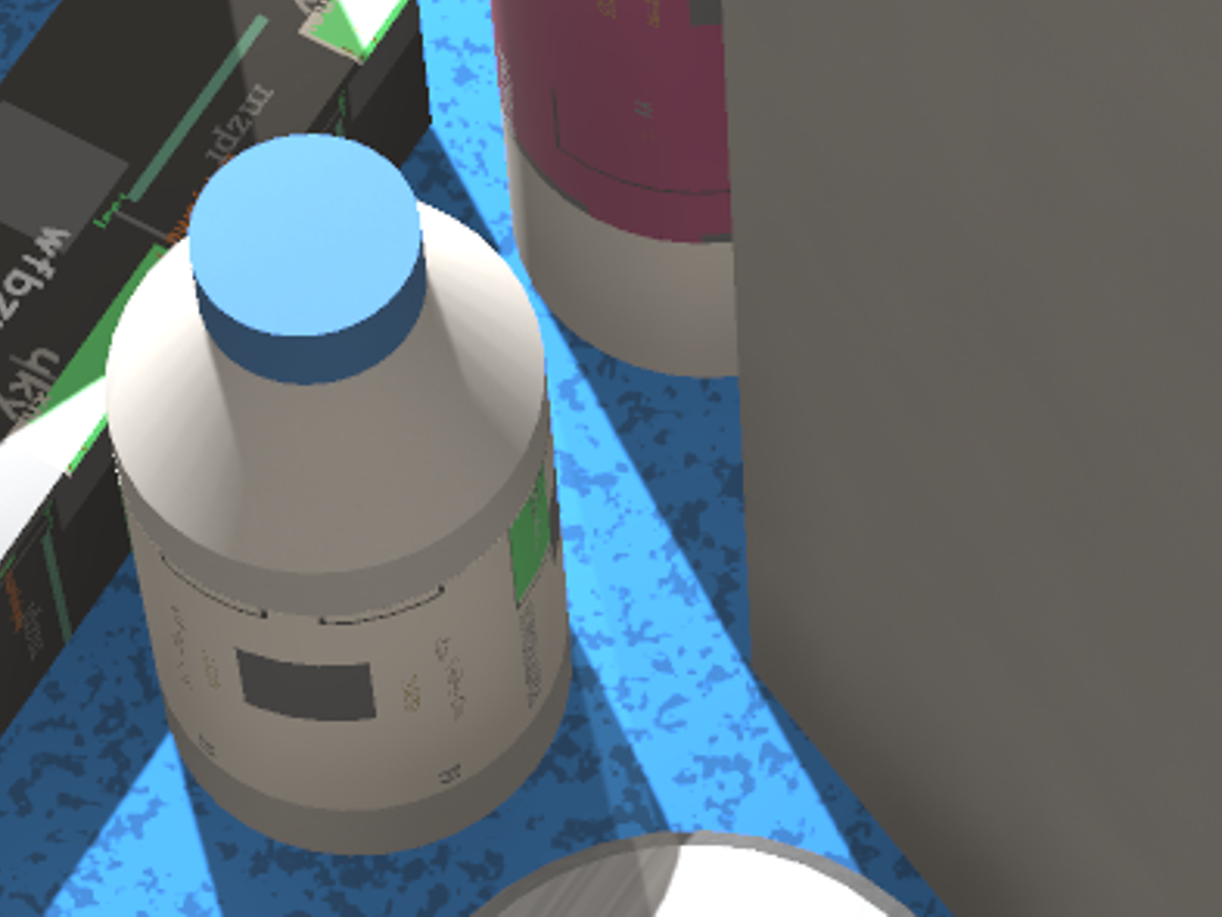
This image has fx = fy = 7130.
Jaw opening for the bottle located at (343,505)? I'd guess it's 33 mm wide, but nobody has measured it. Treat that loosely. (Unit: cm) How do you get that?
Distance from the camera ~ 95.1 cm
Opposite edges: (129, 529), (552, 459)
Size in the image = sqrt((552 - 129)**2 + (529 - 459)**2) = 429 px
Real size = distance from the camera * size in the image / focal length = 95.1 * 429 / 7130 = 5.7 cm
